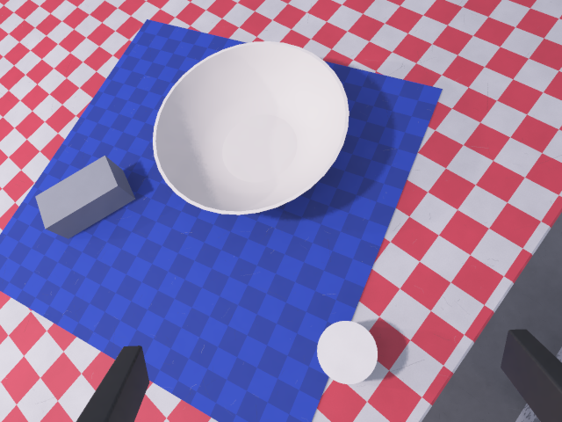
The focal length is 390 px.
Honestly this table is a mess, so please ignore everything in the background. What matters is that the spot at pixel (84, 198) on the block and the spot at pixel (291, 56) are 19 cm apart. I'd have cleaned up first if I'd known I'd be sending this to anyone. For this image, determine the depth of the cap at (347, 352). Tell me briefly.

The depth is 22.5 cm.

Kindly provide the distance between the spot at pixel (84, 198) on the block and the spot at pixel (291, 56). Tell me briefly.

According to the information above, 19 cm.

